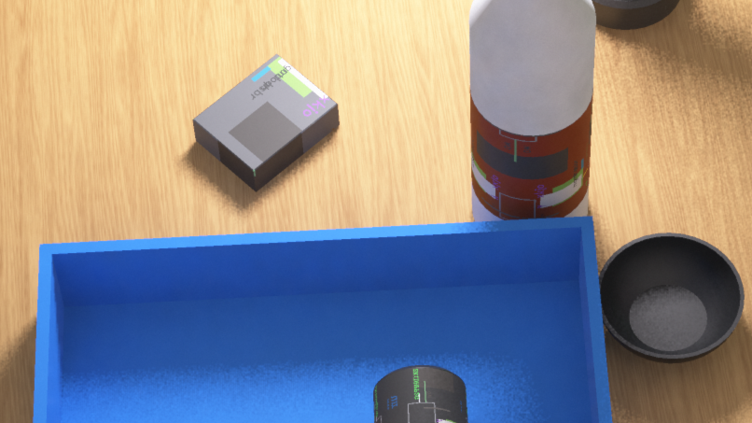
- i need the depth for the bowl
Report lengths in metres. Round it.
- 2.1 m
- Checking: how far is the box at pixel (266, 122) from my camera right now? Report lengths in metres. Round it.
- 2.2 m
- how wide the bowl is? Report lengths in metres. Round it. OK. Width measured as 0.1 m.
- 0.1 m
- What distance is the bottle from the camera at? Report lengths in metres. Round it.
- 1.9 m
